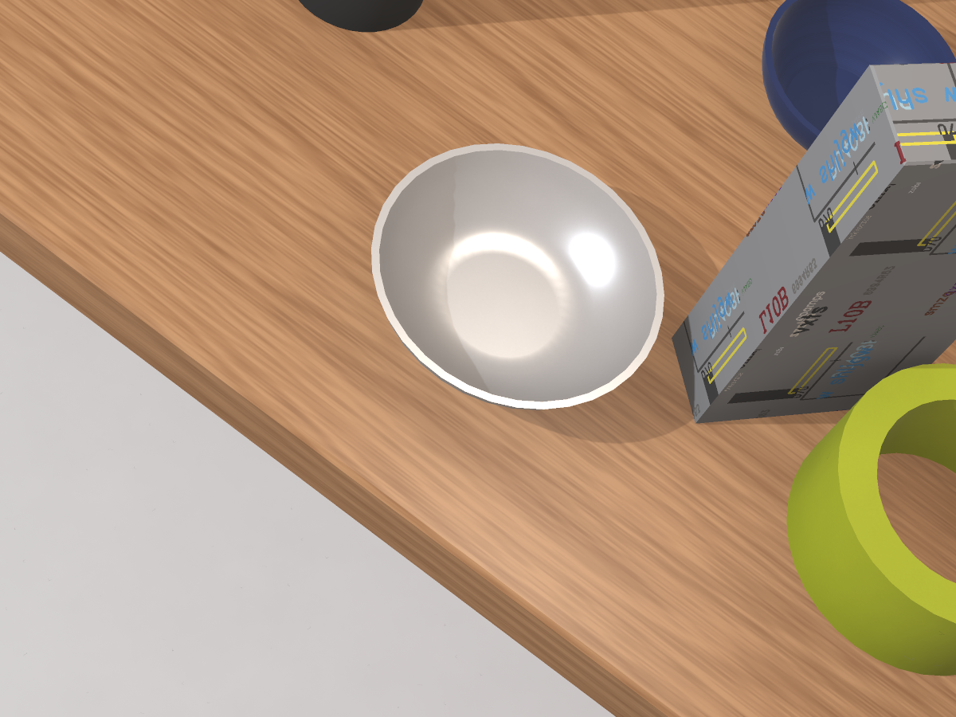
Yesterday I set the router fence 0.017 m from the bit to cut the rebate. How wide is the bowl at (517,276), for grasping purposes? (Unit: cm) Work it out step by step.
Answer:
Depth: about 75.6 cm
Edge pixels: (411, 171), (621, 381)
Size in the image = sqrt((621 - 411)^2 + (381 - 171)^2) = 297 px
Focal length: about 2040 px
Actual size = depth * size in the image / focal length = 75.6 * 297 / 2040 = 11.0 cm
